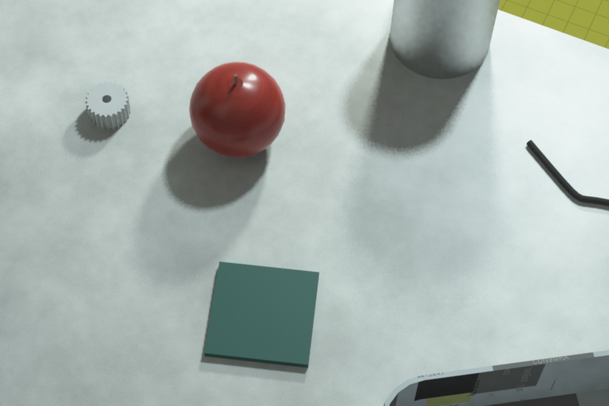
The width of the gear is 0.034 m.
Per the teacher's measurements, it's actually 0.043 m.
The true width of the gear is 0.043 m.
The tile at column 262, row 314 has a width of 0.095 m.
